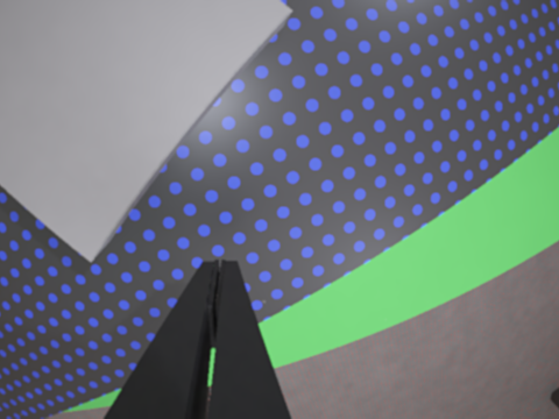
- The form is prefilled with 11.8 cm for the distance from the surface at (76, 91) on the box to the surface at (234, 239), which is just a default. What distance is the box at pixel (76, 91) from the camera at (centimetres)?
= 11.2
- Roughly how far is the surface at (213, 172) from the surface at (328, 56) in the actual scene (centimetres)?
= 7.3
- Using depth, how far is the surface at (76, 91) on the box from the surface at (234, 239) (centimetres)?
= 9.5
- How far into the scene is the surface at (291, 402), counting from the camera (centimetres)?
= 101.8
